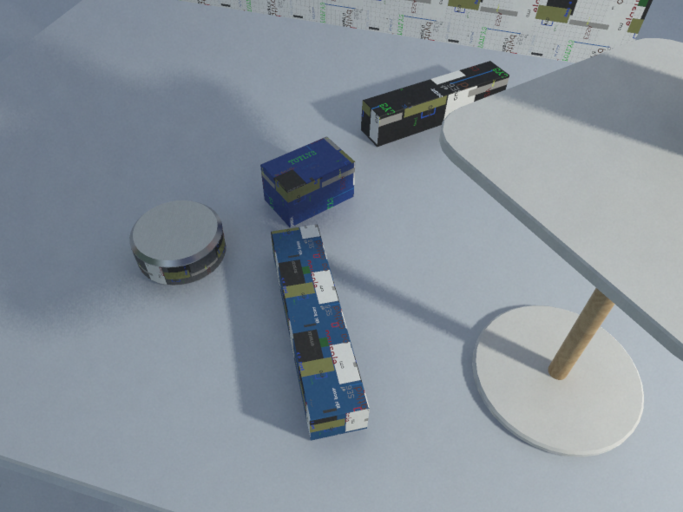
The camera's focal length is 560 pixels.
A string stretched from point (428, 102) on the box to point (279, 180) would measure 22 cm.
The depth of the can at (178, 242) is 50.7 cm.
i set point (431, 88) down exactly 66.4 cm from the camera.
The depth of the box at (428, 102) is 64.8 cm.
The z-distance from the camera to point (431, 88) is 66.4 cm.
